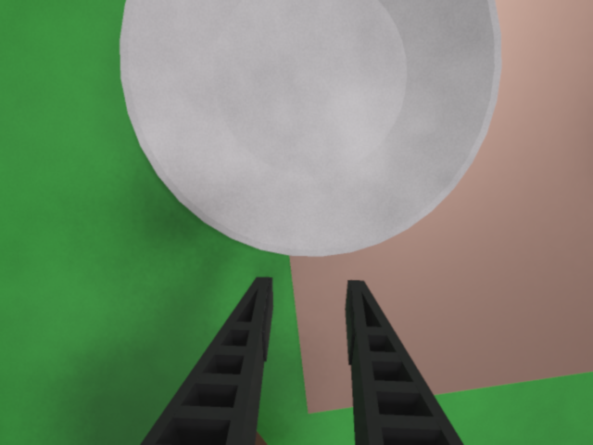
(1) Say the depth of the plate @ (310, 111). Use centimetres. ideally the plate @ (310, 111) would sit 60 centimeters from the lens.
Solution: approximately 19.6 centimeters
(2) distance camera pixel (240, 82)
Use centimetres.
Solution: approximately 19.1 centimeters
